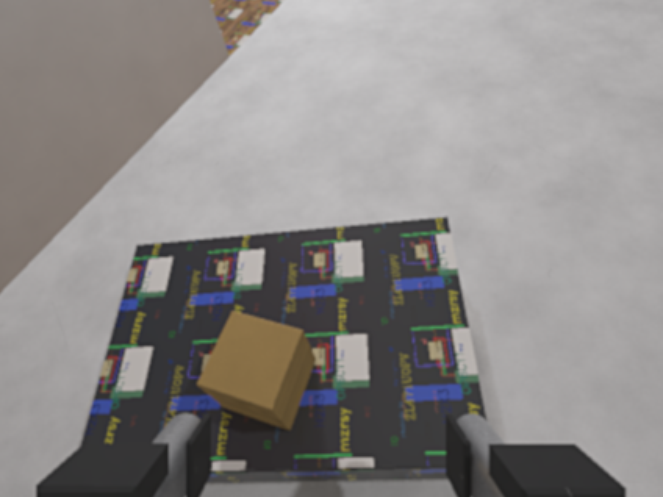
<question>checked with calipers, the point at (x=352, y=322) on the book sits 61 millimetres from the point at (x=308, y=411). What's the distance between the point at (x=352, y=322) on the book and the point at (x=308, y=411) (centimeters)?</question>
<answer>6.1 cm</answer>
